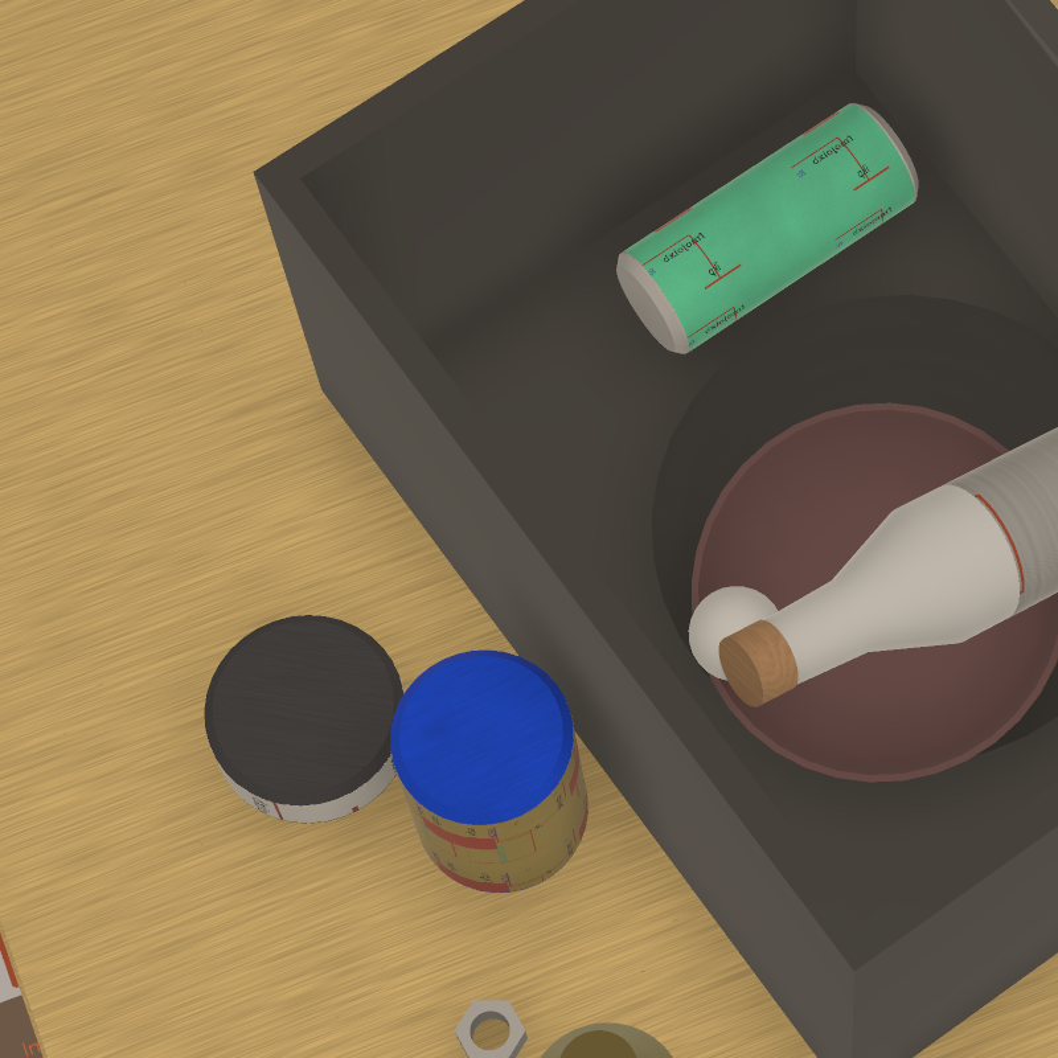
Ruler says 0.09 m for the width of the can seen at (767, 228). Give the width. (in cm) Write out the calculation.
True size = 9.0 cm, as given
No estimate is needed, so the answer is 9.0 cm.
